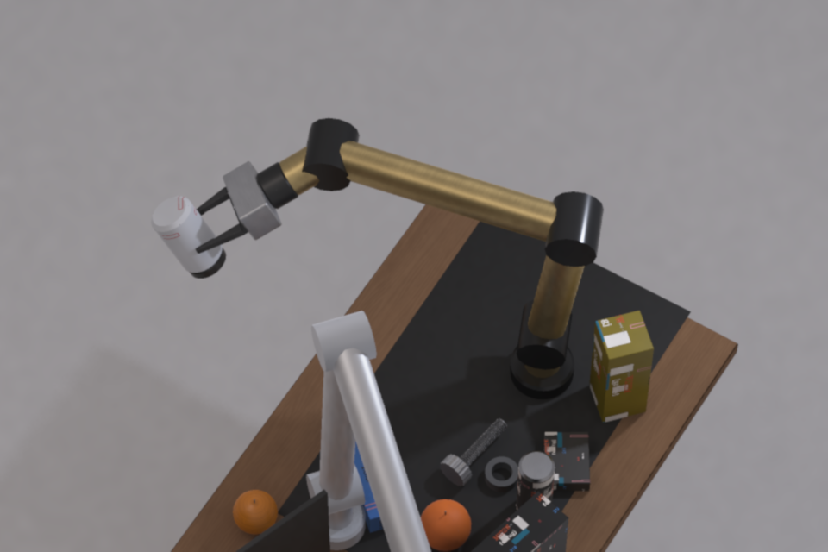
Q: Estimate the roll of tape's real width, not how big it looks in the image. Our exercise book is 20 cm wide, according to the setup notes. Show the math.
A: Depth: about 513.4 cm
Edges: (485, 474), (517, 474)
Apparent size = 517 - 485 = 32 px
Focal length: about 3420 px
Actual size = depth * apparent size / focal length = 513.4 * 32 / 3420 = 4.8 cm
